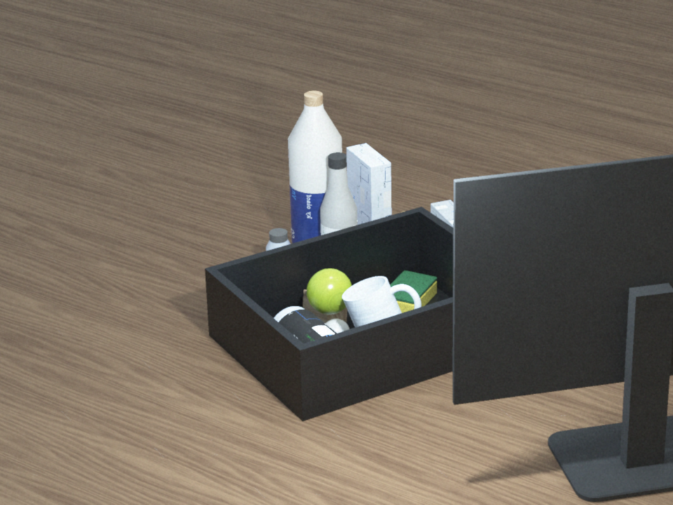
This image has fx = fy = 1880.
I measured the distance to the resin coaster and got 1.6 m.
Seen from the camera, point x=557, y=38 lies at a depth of 4.09 m.
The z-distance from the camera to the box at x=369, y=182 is 3.14 m.
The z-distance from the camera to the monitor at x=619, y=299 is 2.5 m.
